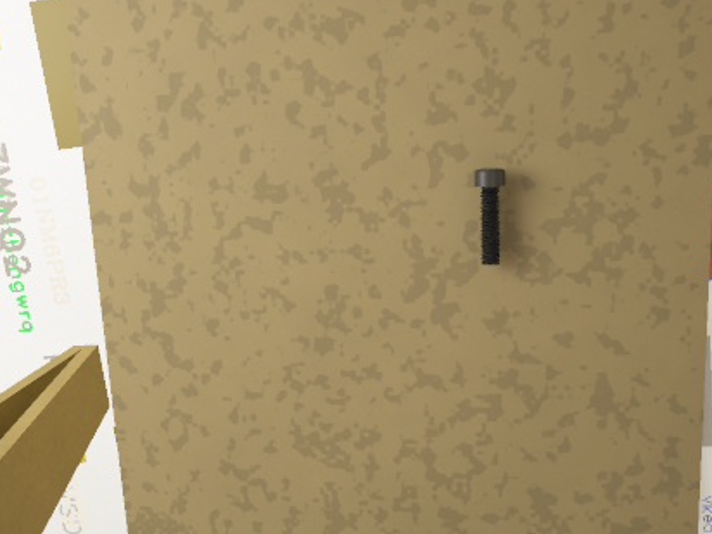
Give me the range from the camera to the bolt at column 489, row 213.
304 mm
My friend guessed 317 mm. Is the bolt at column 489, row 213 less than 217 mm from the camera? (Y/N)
N
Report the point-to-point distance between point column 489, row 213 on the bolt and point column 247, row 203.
107 mm
